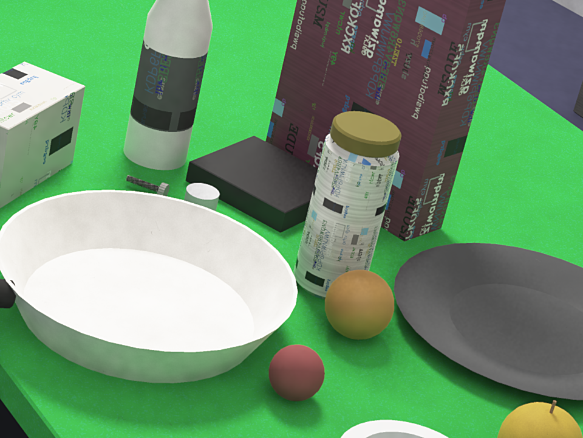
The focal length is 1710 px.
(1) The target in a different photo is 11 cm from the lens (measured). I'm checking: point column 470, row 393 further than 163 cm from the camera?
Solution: no
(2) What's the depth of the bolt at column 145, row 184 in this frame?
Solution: 155 cm
